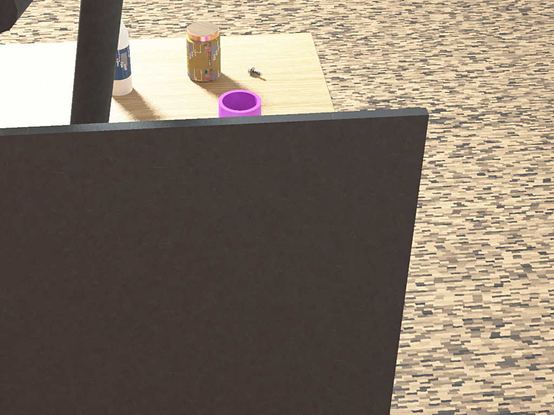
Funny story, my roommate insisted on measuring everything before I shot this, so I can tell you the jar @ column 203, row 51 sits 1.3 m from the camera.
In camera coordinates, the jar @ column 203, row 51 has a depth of 1.3 m.
